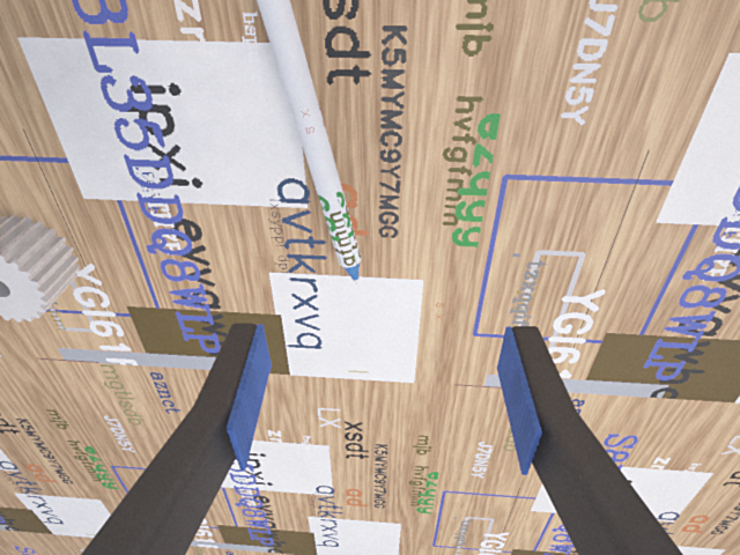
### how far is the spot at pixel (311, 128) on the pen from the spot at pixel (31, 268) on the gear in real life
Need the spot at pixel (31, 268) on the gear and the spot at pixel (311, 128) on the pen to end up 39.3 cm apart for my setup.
Roughly 12.1 cm.

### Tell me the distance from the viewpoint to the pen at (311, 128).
About 15.2 cm from the camera.

